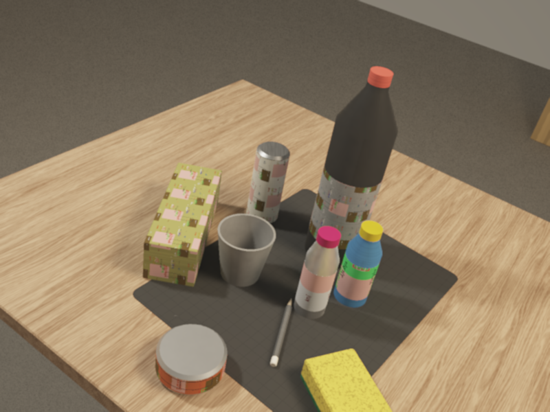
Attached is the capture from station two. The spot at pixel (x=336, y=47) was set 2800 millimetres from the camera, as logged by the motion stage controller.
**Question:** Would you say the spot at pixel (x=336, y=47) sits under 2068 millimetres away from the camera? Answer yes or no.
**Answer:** no

